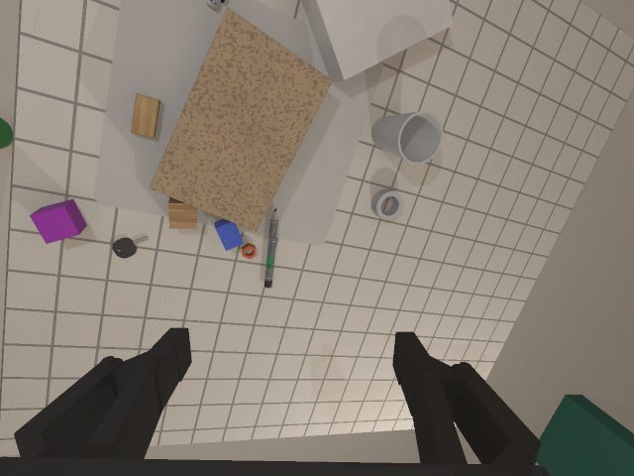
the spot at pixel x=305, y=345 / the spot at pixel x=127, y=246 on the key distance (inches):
13.1
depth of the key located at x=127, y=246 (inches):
18.1
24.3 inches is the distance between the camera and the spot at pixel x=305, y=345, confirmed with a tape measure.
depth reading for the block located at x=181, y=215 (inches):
17.2
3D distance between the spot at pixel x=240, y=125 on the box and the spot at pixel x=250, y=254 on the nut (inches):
7.6
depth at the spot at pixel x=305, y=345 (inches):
24.3
